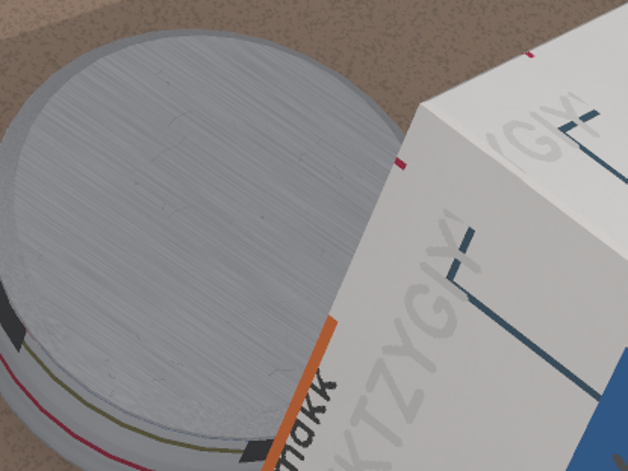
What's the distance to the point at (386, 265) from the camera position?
About 0.661 m
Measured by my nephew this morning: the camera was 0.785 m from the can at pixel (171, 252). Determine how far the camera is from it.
0.785 m
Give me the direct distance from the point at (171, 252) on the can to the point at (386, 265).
About 0.129 m
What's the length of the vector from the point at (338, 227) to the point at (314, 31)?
About 0.074 m
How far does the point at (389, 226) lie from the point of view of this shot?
About 0.658 m
